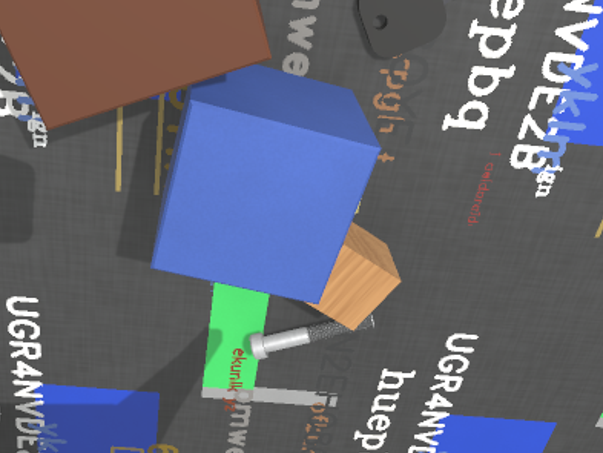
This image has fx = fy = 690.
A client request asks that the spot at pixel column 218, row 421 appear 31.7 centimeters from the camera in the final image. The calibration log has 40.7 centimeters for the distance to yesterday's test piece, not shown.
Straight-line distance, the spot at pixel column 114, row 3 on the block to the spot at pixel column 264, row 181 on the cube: 5.3 centimeters.
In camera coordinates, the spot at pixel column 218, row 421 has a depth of 26.8 centimeters.
